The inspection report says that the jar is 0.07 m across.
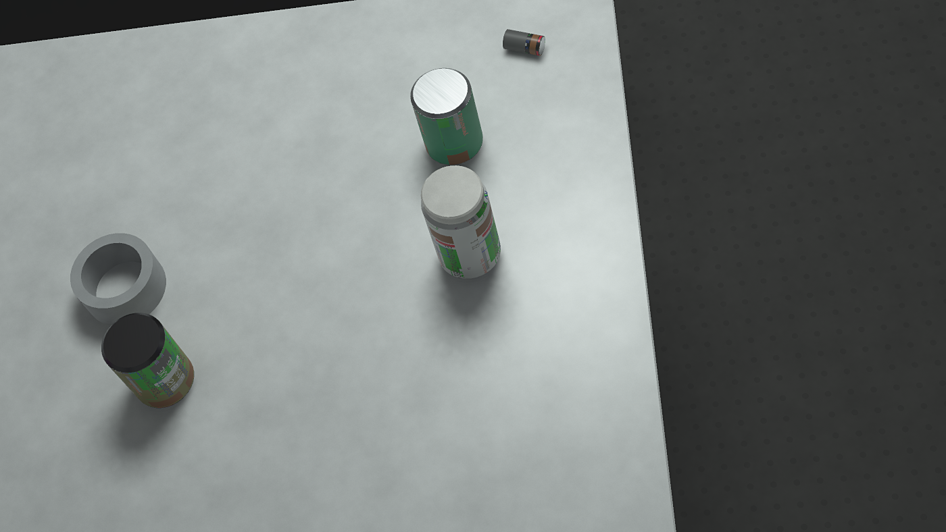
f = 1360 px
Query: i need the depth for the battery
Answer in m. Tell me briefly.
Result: Depth: 1.66m.
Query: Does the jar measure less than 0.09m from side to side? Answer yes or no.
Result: Yes.
